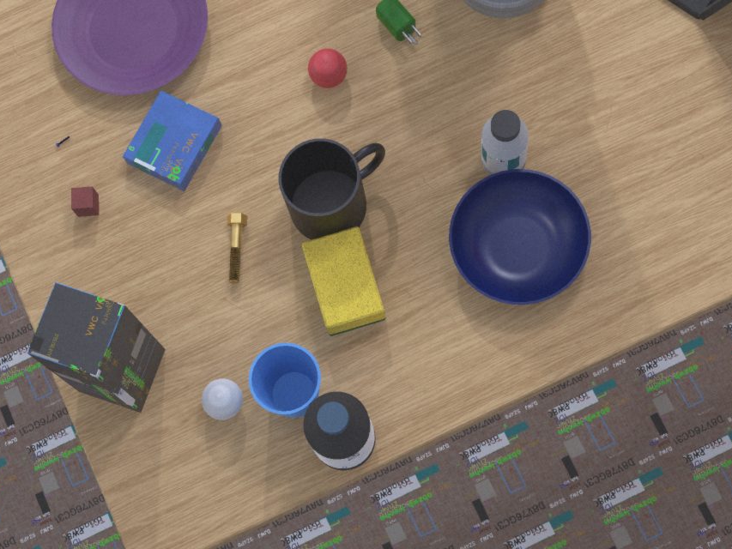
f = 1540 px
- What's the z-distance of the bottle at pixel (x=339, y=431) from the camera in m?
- Measured from the camera, the bottle at pixel (x=339, y=431) is 1.46 m away.
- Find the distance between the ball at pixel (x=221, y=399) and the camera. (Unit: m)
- The z-distance from the camera to the ball at pixel (x=221, y=399) is 1.57 m.
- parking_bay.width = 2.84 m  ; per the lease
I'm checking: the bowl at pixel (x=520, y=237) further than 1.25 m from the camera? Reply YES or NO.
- YES.
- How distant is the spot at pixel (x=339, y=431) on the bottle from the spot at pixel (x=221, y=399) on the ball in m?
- The 3D distance between the spot at pixel (x=221, y=399) on the ball and the spot at pixel (x=339, y=431) on the bottle comes to 0.17 m.
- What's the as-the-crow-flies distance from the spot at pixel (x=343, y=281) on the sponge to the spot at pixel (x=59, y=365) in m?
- Measured point to point, the spot at pixel (x=343, y=281) on the sponge and the spot at pixel (x=59, y=365) are 0.31 m apart.
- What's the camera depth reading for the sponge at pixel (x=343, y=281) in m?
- Along the camera's viewing axis, the sponge at pixel (x=343, y=281) is 1.6 m out.
